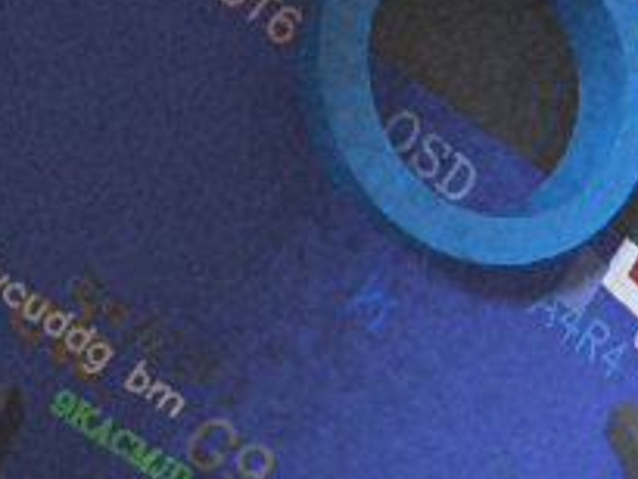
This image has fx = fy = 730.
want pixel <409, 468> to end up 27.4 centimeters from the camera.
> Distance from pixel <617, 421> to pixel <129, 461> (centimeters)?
12.5 centimeters
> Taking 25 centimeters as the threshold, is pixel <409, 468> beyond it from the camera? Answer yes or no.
No
